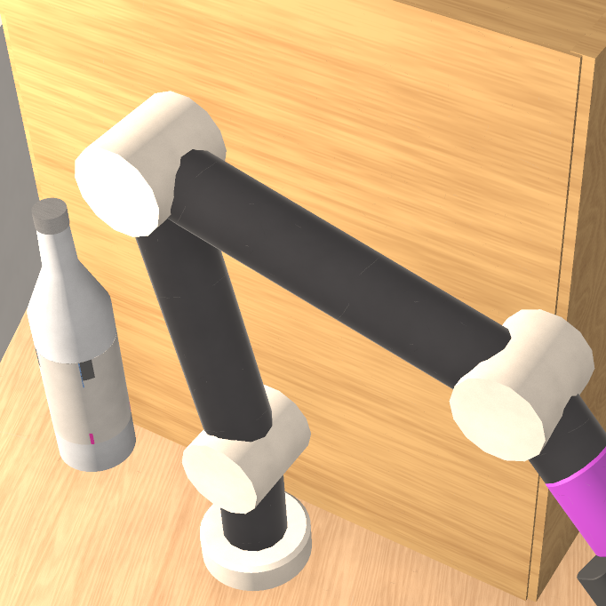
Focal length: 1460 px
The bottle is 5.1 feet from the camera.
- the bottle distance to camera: 5.1 feet
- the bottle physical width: 0.3 feet
